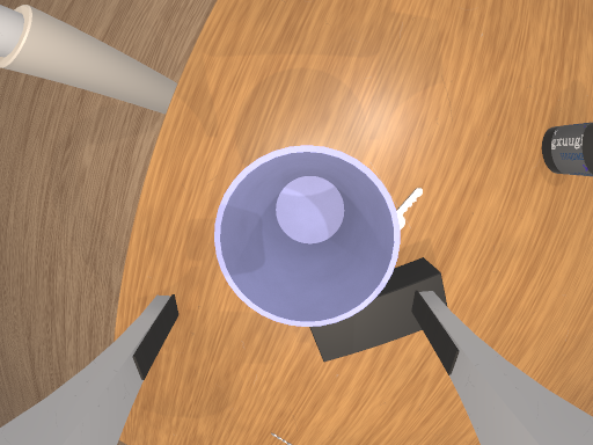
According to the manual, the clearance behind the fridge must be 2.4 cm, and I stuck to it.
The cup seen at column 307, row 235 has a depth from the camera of 25.5 cm.
